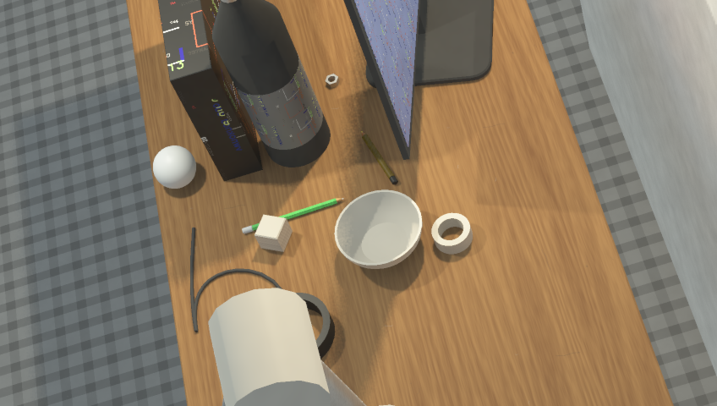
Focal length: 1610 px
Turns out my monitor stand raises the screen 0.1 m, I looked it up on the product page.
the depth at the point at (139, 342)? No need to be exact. About 3 m.
